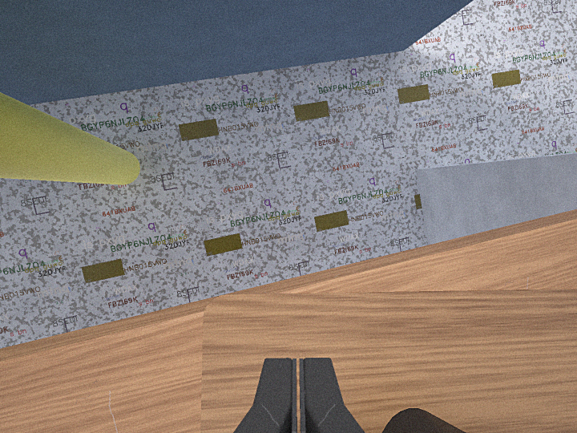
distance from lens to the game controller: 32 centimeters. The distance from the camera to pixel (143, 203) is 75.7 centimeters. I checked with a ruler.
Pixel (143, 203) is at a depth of 75.7 centimeters.
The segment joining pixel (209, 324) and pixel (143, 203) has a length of 64.9 centimeters.
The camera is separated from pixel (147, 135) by 75 centimeters.
